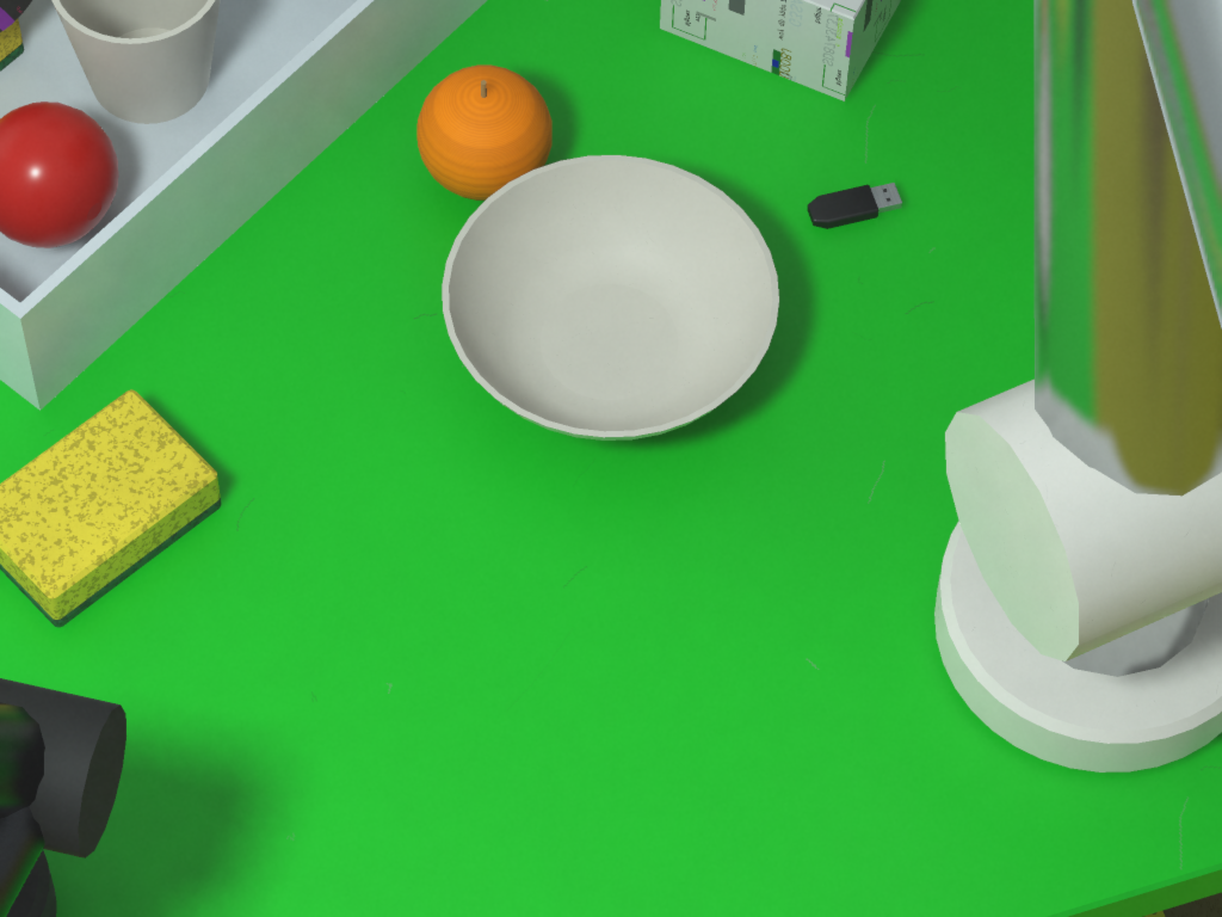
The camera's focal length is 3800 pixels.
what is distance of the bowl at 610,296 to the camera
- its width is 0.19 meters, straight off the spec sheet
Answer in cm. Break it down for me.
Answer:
Real size ≈ 19.0 cm (as stated)
Endpoints: (443, 297), (778, 297)
Apparent size = 778 − 443 = 335 px
Depth = focal length × real size / apparent size = 3800 × 19.0 / 335 = 215.5 cm
